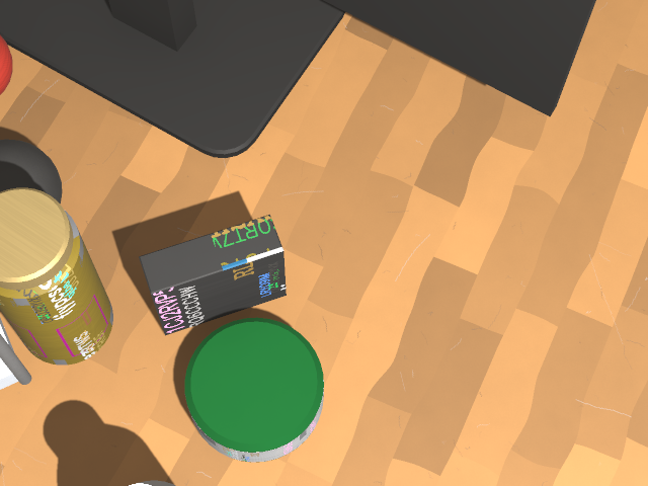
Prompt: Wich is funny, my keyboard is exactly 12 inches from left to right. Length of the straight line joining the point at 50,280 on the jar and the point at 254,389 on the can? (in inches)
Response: approx 5.8 inches

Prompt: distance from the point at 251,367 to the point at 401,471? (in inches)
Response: 4.5 inches

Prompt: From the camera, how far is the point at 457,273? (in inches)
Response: 31.6 inches from the camera.

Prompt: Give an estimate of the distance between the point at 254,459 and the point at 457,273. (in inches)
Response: ~7.2 inches

